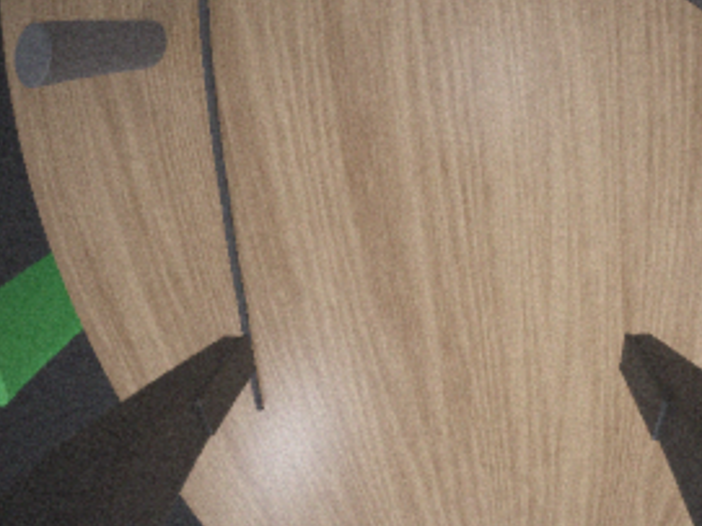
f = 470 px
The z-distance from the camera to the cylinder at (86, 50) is 154 millimetres.
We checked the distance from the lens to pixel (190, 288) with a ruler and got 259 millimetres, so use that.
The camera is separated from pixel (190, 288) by 259 millimetres.
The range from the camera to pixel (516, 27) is 166 millimetres.
